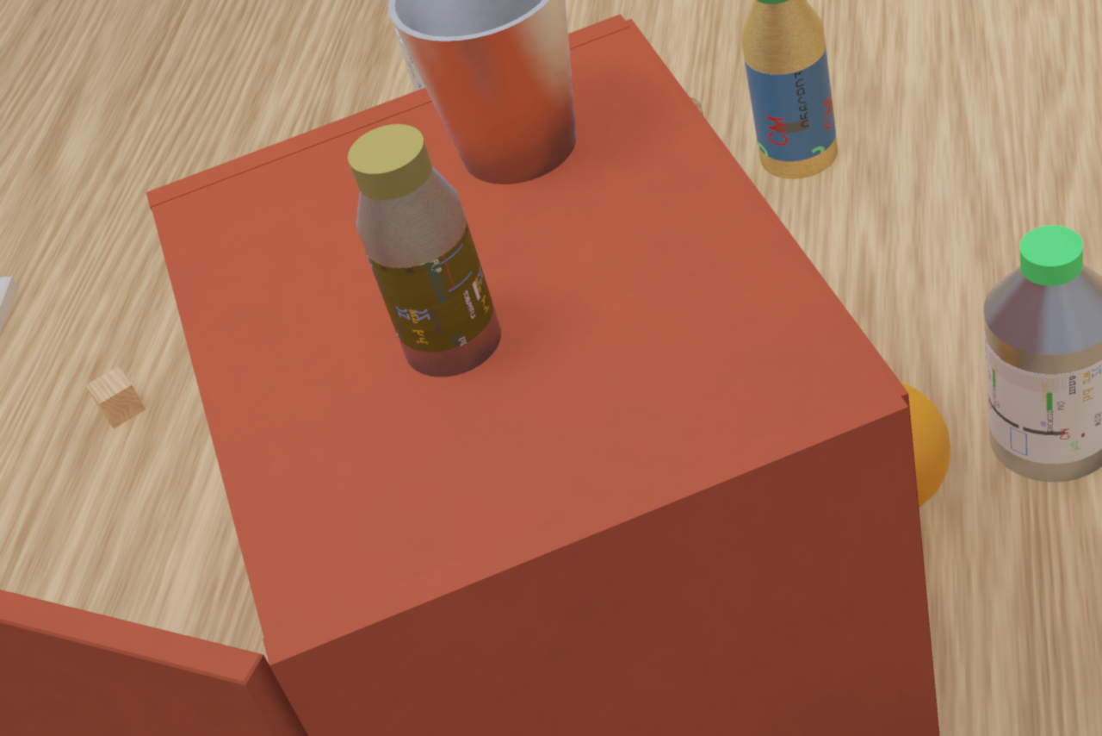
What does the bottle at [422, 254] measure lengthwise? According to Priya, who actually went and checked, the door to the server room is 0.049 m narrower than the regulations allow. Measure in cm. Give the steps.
Distance from the camera ≈ 68.1 cm
Opposite edges: (379, 128), (461, 373)
Span in the image = √((461 - 379)² + (373 - 128)²) = 258 px
Focal length ≈ 1700 px
Actual span = distance from the camera × span in the image / focal length = 68.1 × 258 / 1700 = 10.3 cm
